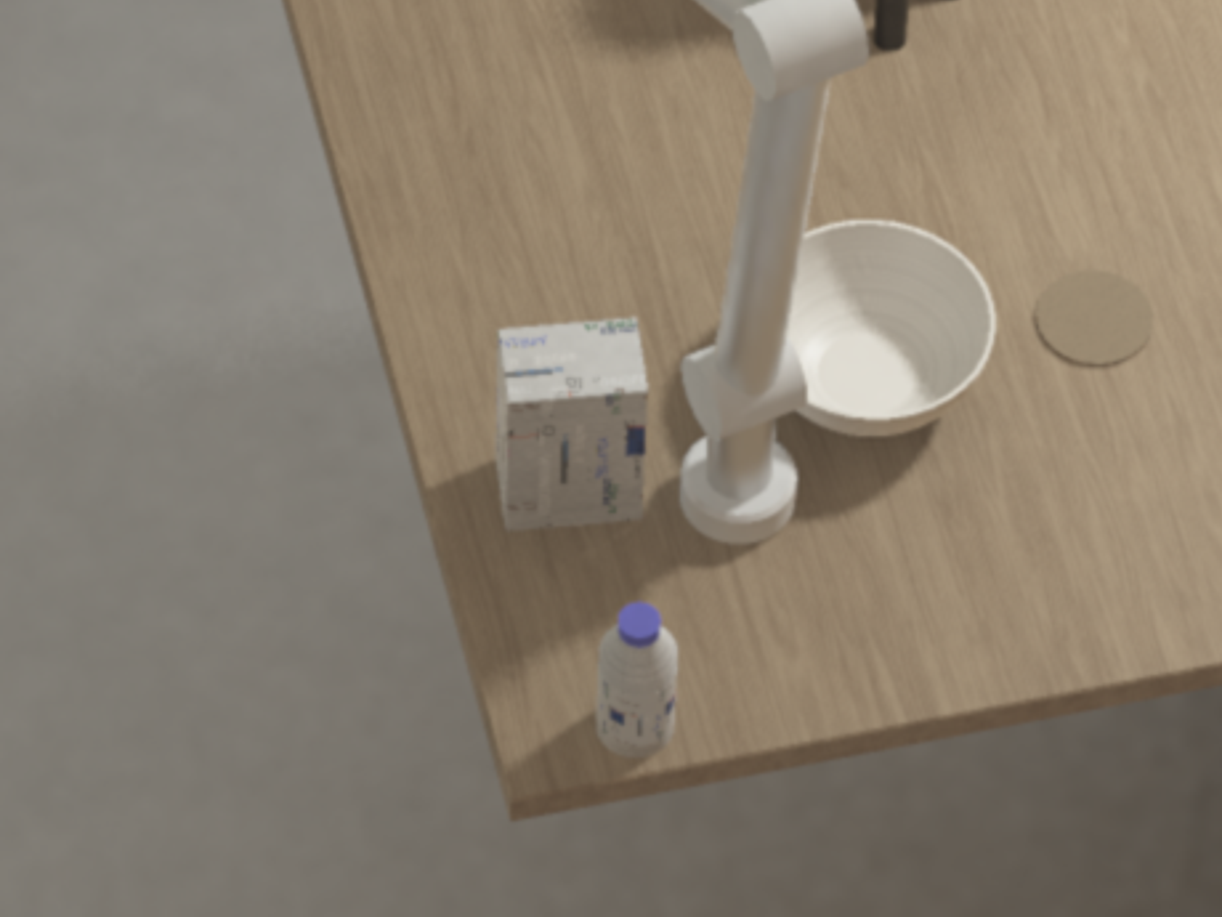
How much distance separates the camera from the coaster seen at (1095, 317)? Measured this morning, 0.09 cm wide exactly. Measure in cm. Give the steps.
0.09 cm can't be right, so I'll go by the picture.
Actual size ≈ 8.6 cm
Opposite edges: (1037, 318), (1151, 318)
Apparent size = 1151 - 1037 = 114 px
Focal length ≈ 7390 px
Distance from the camera = focal length × actual size / apparent size = 7390 × 8.6 / 114 = 557.5 cm
